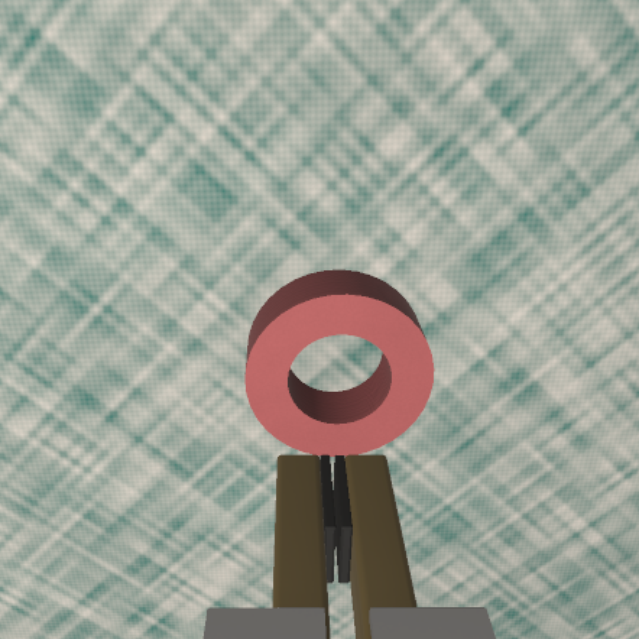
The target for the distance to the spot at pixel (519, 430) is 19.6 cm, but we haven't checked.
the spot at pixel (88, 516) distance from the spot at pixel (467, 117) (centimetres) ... 19.2
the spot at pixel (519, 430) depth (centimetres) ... 23.9
